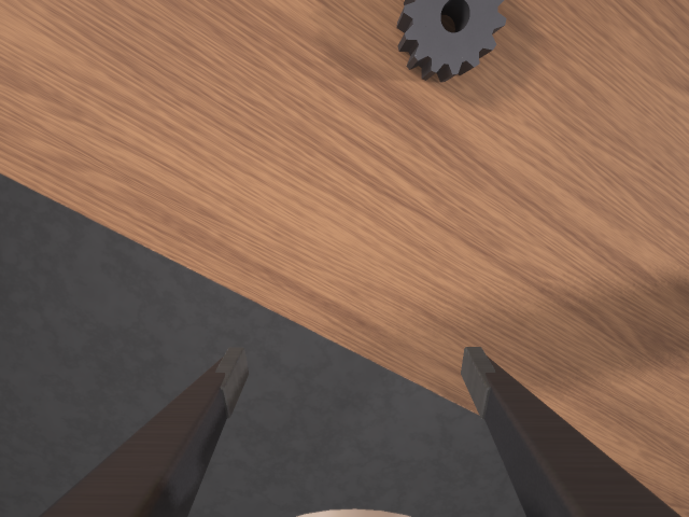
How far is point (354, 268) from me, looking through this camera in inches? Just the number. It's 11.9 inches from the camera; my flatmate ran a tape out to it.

11.9

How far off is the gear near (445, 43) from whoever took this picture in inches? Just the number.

8.4

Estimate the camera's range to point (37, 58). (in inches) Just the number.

9.5

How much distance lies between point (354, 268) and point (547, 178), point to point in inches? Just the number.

7.5

